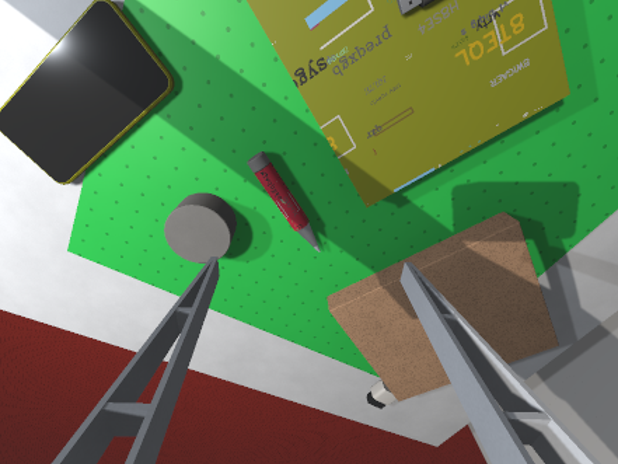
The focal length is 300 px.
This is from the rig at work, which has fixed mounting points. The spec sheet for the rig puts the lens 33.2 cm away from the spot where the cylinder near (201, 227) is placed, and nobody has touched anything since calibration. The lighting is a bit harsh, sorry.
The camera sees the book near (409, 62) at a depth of 27.5 cm.
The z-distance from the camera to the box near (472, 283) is 39.7 cm.
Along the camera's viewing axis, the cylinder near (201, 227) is 33.2 cm out.
